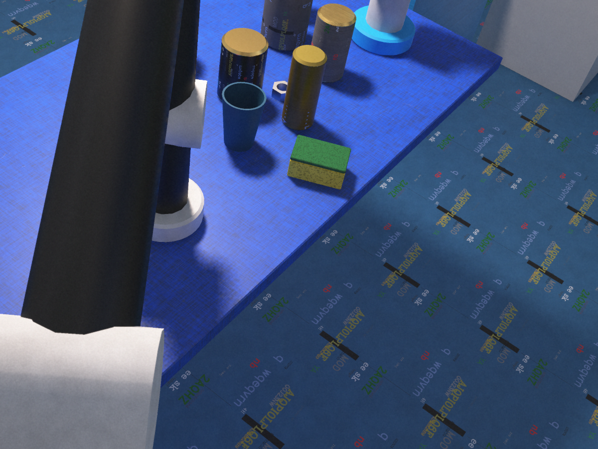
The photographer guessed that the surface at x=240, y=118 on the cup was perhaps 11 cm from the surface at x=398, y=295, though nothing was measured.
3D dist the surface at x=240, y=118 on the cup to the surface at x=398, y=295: 119.8 cm
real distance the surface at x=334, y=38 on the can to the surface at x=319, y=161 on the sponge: 25.3 cm
